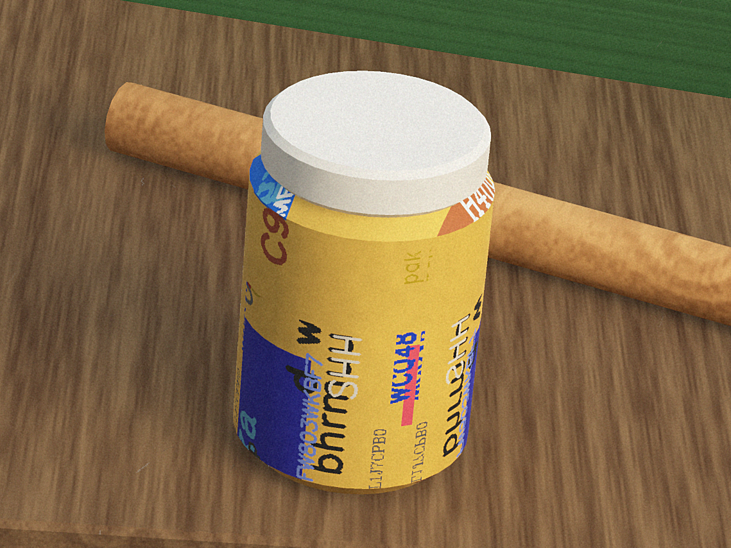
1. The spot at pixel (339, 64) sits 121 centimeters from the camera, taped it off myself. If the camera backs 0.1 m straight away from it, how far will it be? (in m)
1.31
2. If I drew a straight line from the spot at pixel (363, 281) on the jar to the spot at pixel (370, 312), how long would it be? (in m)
0.011
